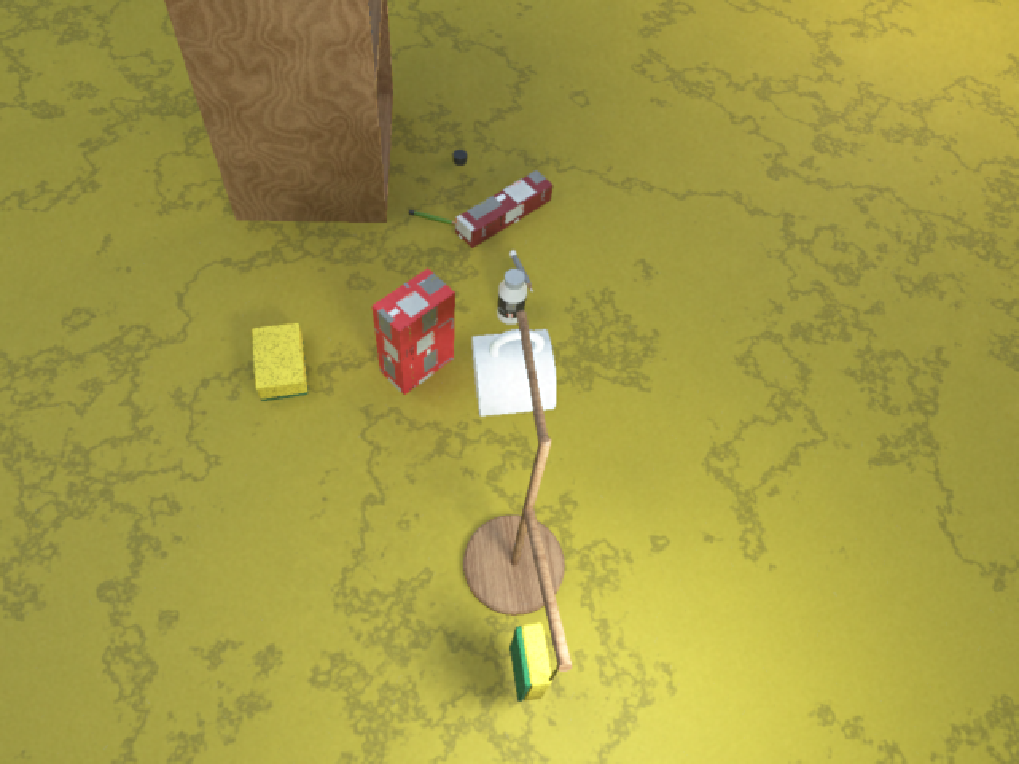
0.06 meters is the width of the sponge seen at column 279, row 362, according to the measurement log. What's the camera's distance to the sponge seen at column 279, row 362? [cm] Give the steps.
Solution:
Actual span ≈ 6.0 cm (from the question)
Opposite edges: (254, 364), (303, 359)
Apparent span = √((303 - 254)² + (364 - 359)²) = 49 px
Focal length ≈ 780 px
Distance from the camera = focal length · actual span / apparent span = 780 · 6.0 / 49 = 95.5 cm
